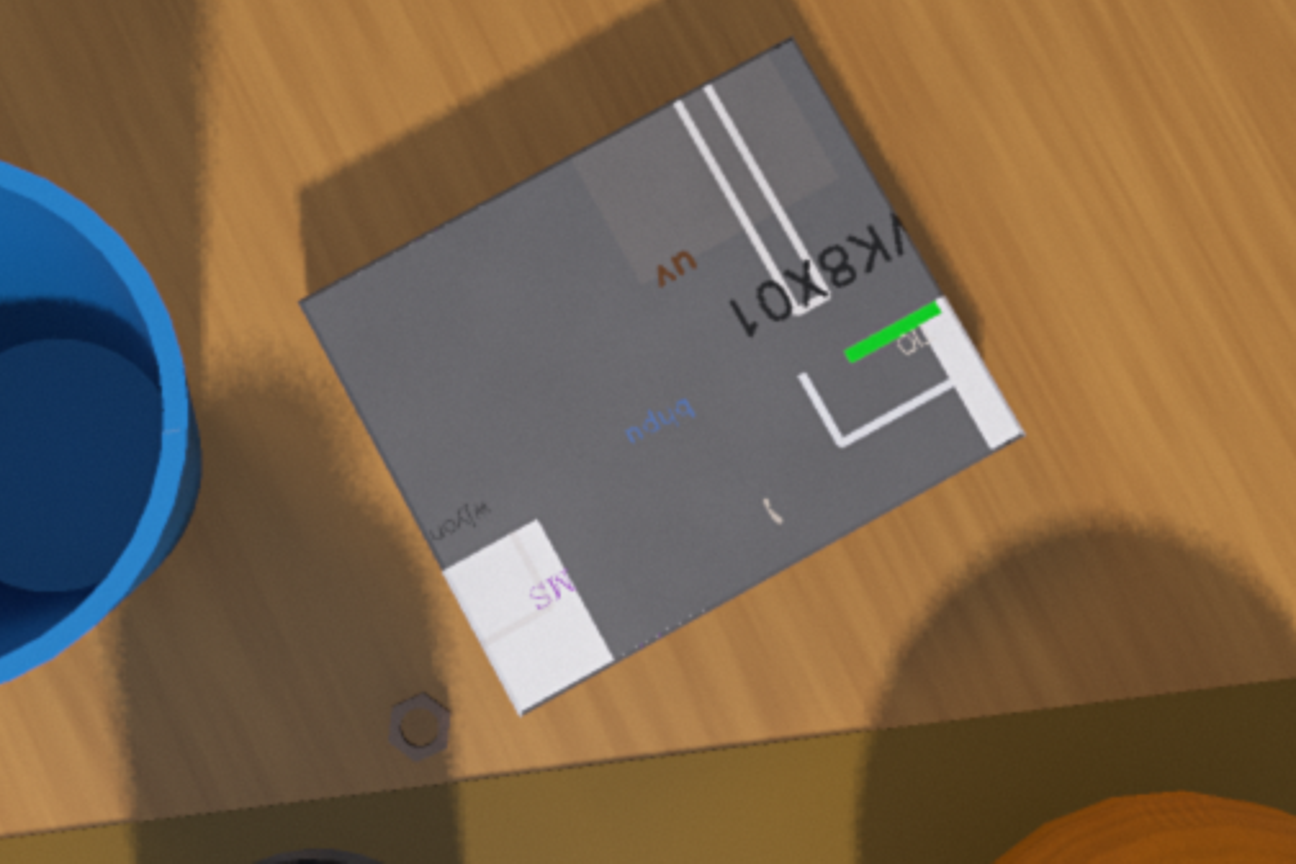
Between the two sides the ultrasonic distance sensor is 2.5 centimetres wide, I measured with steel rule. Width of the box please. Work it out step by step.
Depth ≈ 34.1 cm
Edge pixels: (410, 508), (907, 232)
Apparent size = √((907 − 410)² + (508 − 232)²) = 568 px
Focal length ≈ 2190 px
Real size = depth × apparent size / focal length = 34.1 × 568 / 2190 = 8.8 cm
